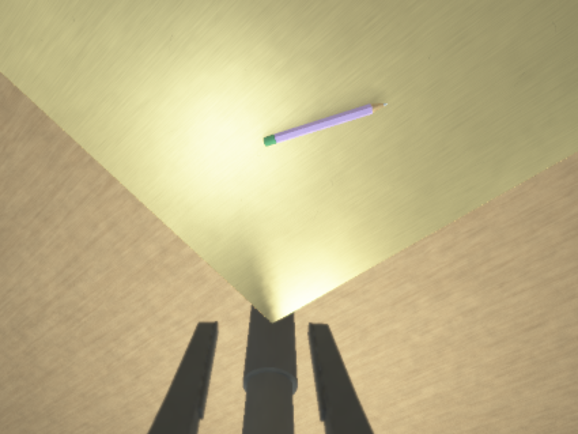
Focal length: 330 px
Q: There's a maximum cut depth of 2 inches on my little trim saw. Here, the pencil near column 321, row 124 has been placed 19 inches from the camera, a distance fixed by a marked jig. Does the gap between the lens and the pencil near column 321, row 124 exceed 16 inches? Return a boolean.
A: True
